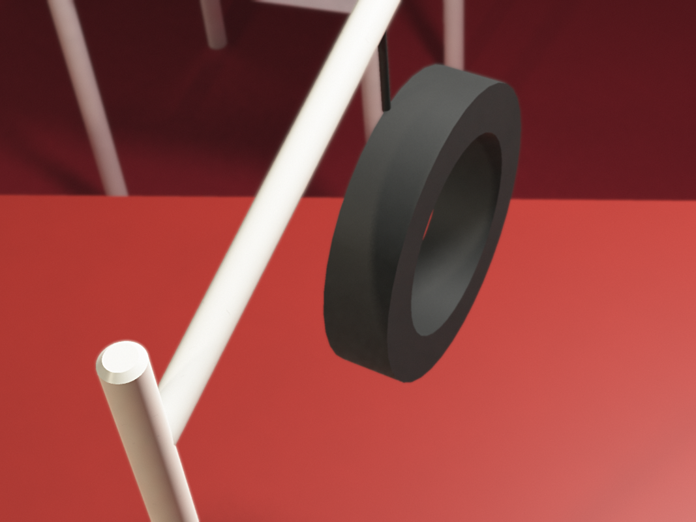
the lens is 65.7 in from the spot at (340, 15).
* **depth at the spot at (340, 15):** 65.7 in
